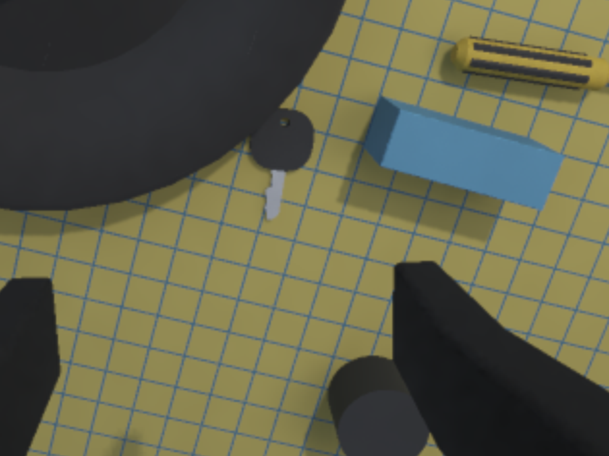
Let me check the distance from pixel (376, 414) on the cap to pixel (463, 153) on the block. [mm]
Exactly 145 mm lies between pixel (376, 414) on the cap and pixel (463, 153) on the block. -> 145 mm.
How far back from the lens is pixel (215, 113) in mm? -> Around 337 mm.
